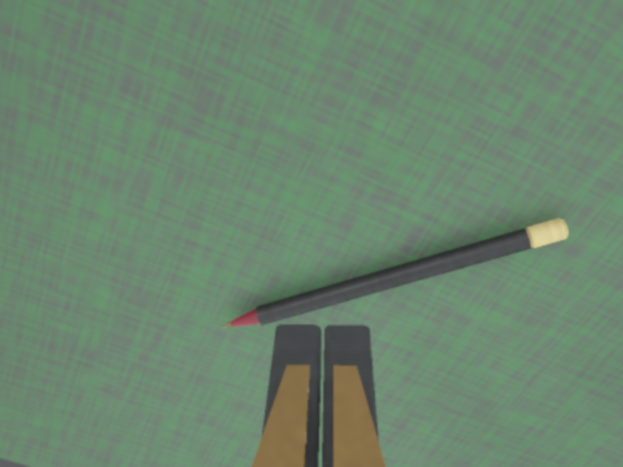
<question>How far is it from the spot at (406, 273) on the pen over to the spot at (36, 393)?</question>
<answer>6.7in.</answer>
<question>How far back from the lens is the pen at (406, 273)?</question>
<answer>8in.</answer>
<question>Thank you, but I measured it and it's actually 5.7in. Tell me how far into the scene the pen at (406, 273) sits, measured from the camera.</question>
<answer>5.7in.</answer>
